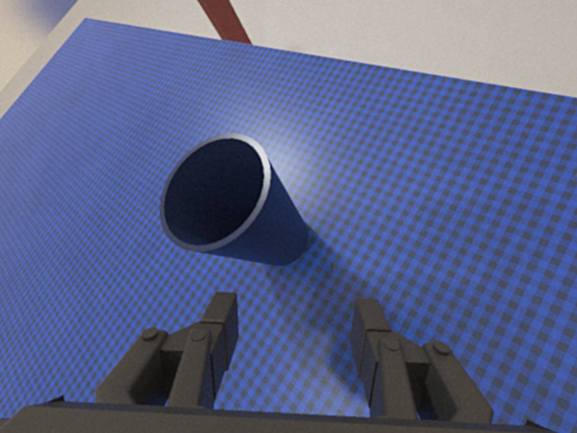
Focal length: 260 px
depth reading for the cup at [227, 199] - 0.19 metres
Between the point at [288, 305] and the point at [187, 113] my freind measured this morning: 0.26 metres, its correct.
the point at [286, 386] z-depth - 0.18 metres
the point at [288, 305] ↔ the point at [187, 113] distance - 0.26 metres
